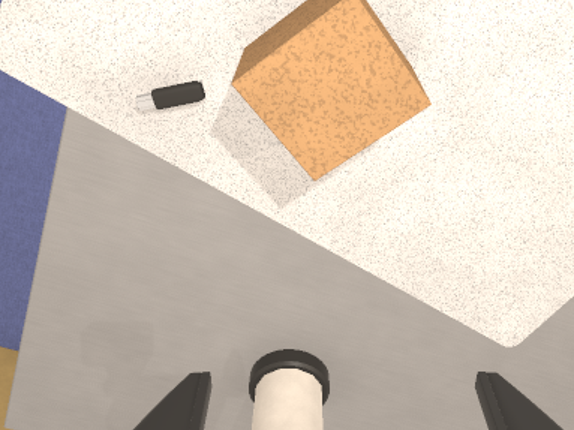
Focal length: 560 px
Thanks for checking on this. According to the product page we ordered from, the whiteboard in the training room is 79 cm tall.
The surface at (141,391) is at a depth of 67 cm.
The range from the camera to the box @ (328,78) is 37 cm.
